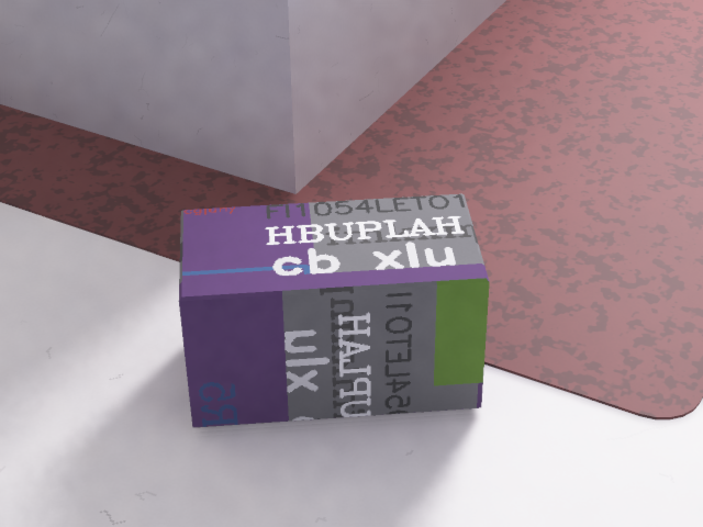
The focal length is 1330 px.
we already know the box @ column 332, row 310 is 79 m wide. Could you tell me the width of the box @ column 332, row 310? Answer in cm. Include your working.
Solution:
79 m can't be right, so I'll go by the picture.
Distance ≈ 34.1 cm
Edges: (181, 319), (488, 298)
Span in the image = √((488 - 181)² + (319 - 298)²) = 308 px
Physical span = distance × span in the image / focal length = 34.1 × 308 / 1330 = 7.9 cm
